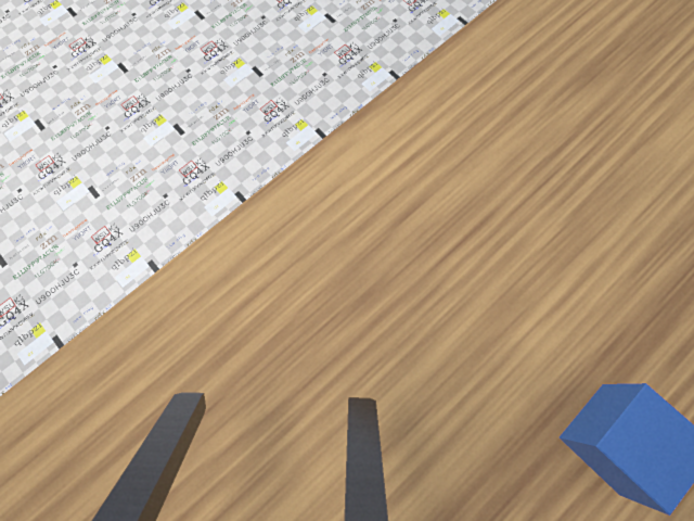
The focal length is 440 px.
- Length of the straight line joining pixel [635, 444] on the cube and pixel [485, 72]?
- 18.4 cm
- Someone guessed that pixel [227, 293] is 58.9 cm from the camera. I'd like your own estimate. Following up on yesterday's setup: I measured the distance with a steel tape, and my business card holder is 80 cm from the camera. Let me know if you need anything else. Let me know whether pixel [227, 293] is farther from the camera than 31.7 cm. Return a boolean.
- false
